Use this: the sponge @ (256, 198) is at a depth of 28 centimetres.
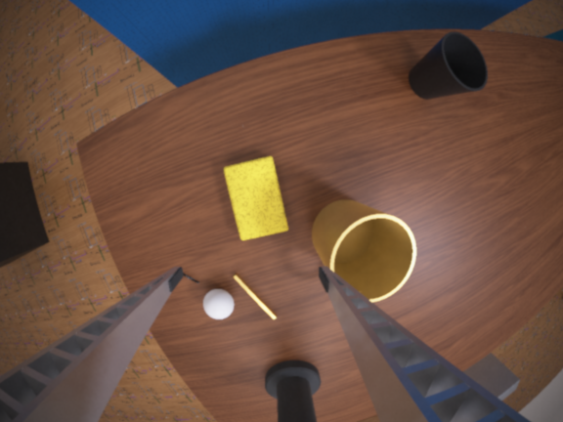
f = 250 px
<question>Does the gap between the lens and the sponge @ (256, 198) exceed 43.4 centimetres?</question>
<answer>no</answer>
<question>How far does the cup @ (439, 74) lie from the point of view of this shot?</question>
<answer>21.3 centimetres from the camera.</answer>
